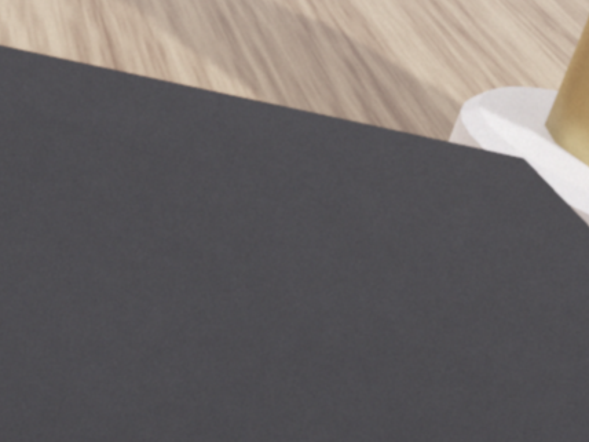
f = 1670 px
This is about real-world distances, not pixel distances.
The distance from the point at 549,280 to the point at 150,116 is 3.2 inches.
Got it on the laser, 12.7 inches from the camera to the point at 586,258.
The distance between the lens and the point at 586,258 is 12.7 inches.
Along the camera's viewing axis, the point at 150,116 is 12.5 inches out.
